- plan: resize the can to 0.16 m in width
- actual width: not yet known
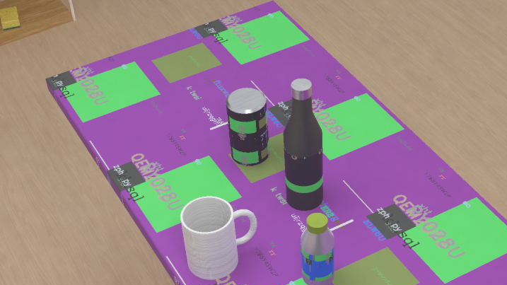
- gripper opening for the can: 0.06 m
